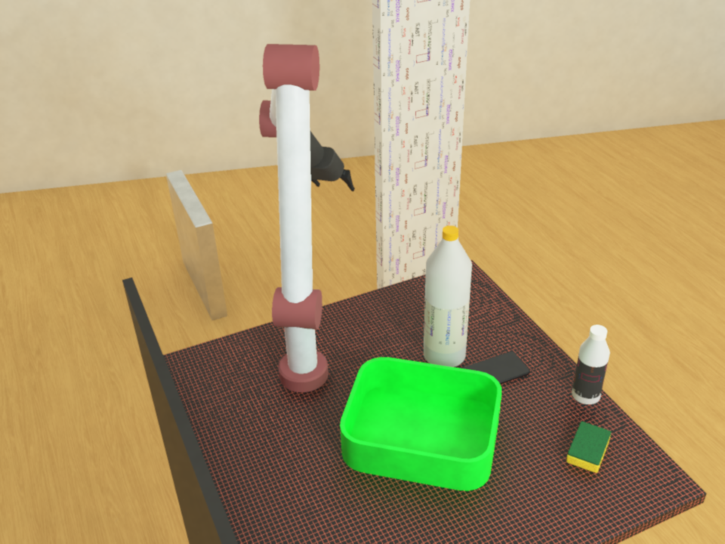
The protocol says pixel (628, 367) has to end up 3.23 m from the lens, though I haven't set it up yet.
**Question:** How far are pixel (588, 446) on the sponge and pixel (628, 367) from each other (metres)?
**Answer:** 1.49 m

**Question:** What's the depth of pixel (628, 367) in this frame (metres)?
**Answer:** 2.84 m

